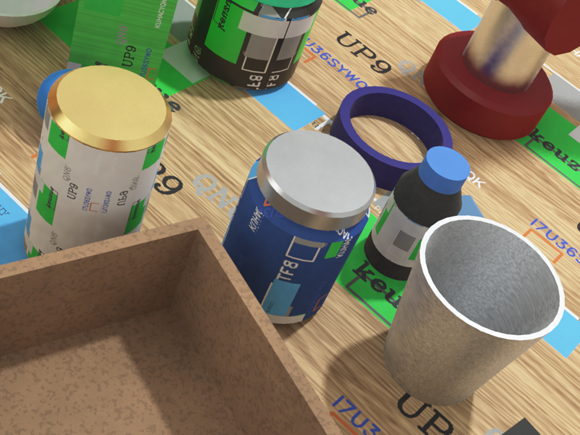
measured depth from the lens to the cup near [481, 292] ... 0.618 metres
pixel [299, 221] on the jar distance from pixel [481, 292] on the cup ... 0.147 metres
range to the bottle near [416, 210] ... 0.621 metres
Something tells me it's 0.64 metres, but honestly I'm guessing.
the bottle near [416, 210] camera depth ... 0.621 metres
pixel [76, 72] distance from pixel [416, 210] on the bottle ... 0.23 metres
